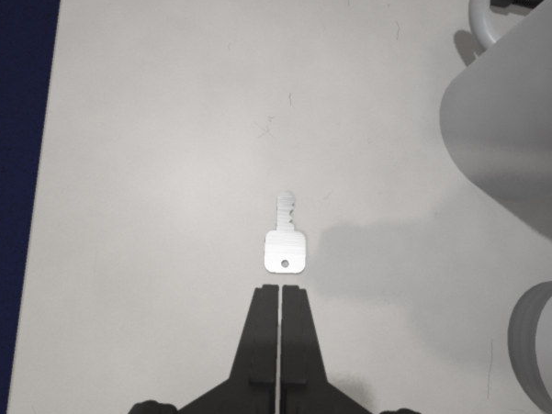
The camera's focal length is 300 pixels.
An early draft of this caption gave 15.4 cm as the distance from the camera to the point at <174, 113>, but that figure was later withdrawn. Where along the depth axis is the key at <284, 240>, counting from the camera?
I'd estimate 14.4 cm.
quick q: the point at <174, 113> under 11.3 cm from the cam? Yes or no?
no
